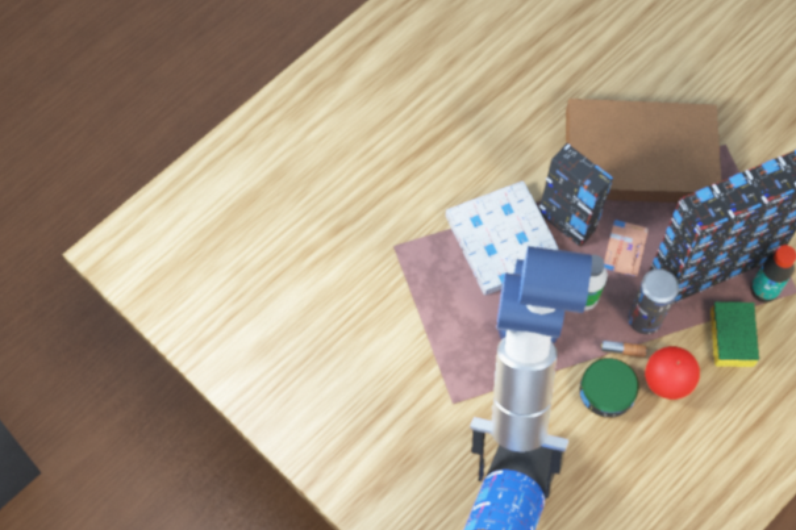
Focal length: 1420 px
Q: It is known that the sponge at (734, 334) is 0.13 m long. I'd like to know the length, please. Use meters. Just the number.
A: 0.13
